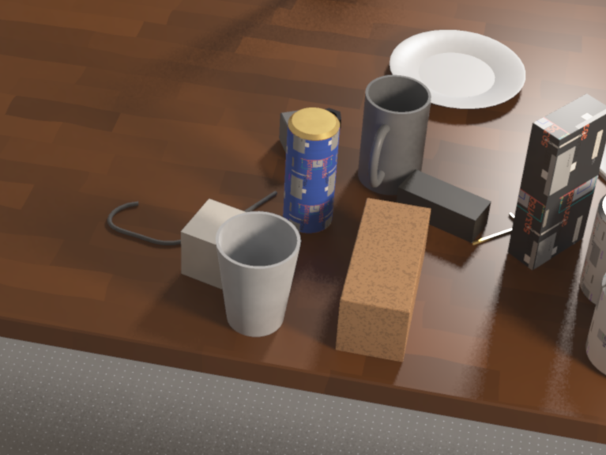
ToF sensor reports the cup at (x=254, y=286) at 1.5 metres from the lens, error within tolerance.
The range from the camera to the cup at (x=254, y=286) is 1.5 metres.
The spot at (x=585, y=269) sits 1.63 metres from the camera.
